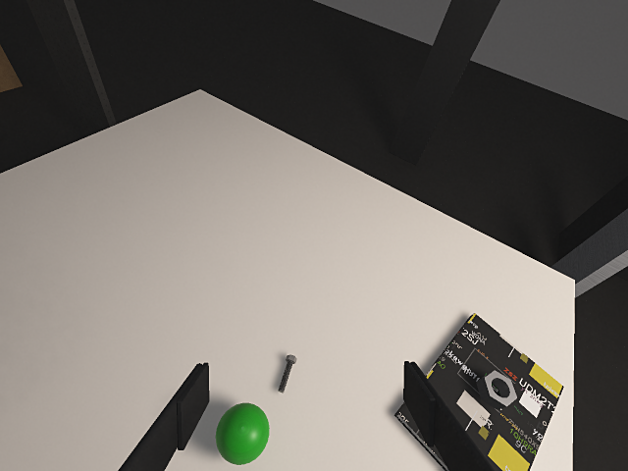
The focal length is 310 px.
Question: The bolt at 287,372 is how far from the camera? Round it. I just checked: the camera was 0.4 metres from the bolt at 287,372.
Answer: 0.4 metres

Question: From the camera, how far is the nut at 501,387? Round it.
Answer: 0.42 metres

